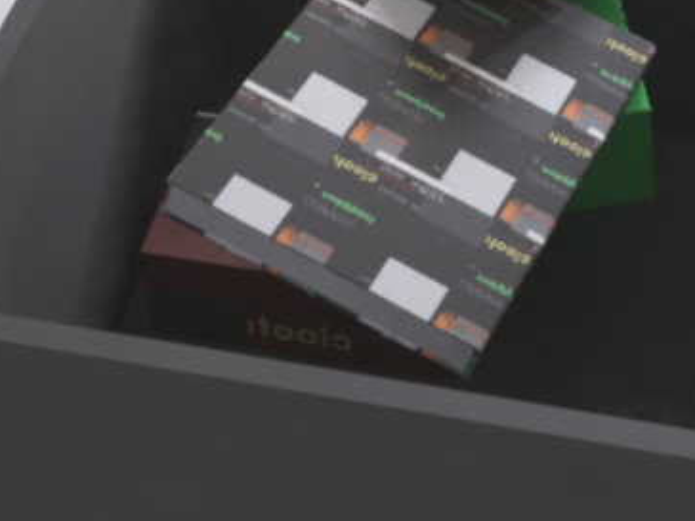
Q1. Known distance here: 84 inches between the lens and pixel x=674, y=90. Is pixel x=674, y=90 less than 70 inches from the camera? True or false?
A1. false

